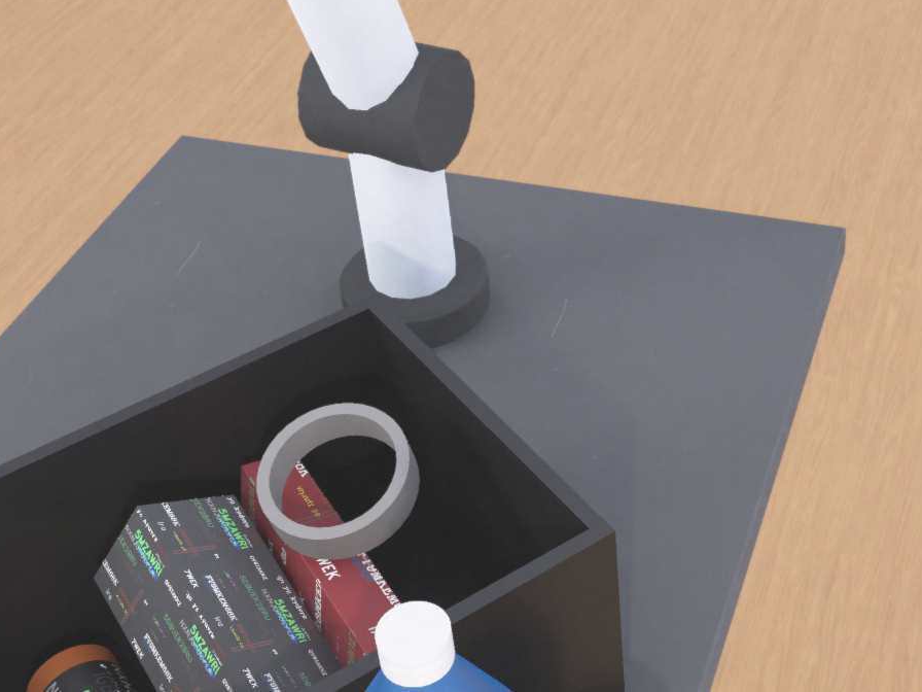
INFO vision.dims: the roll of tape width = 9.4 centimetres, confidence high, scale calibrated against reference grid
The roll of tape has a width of 9.4 centimetres.
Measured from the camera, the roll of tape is 102.6 centimetres away.
